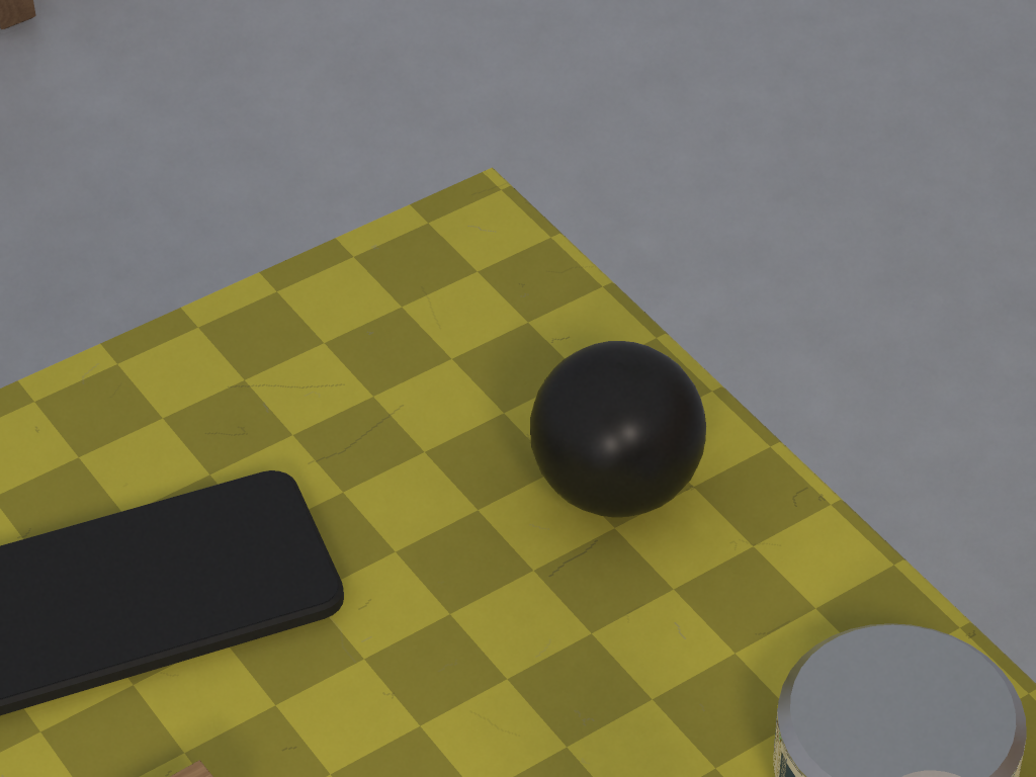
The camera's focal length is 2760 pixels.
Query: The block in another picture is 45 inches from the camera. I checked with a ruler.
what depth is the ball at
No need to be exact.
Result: 40 inches
